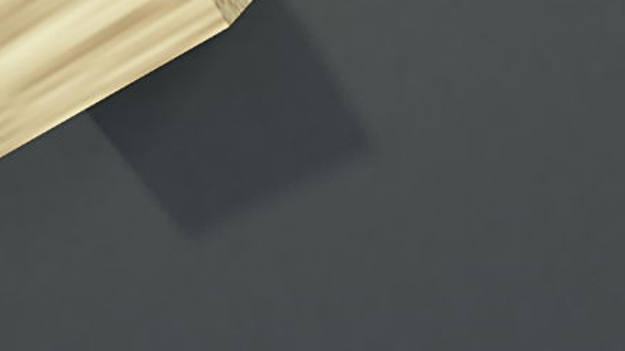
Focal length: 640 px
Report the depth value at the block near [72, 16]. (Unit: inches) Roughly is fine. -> Approximately 7 inches.
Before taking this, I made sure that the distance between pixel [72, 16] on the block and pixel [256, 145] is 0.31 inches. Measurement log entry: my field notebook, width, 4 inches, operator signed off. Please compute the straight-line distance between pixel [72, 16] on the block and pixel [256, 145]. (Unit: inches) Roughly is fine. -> I think there's been a mix-up: it looks like 4 inches, not 0.31 inches.
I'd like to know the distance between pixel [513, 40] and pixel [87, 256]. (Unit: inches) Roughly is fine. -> Approximately 8 inches.
